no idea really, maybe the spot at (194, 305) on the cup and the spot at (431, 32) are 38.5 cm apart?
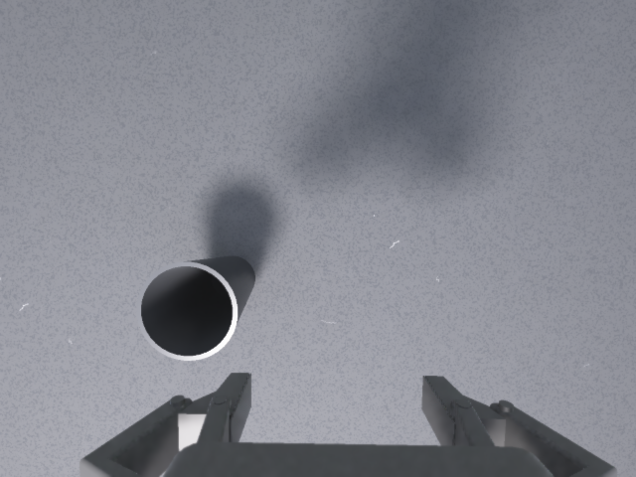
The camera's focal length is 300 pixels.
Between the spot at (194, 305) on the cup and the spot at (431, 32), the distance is 34.5 cm.
